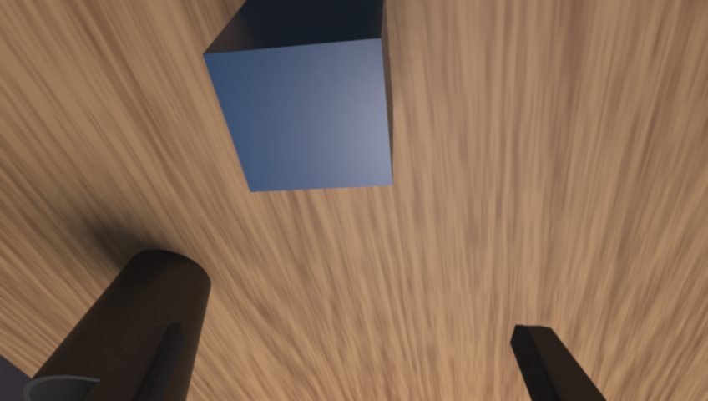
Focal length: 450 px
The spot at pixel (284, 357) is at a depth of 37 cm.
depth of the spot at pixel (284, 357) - 37 cm
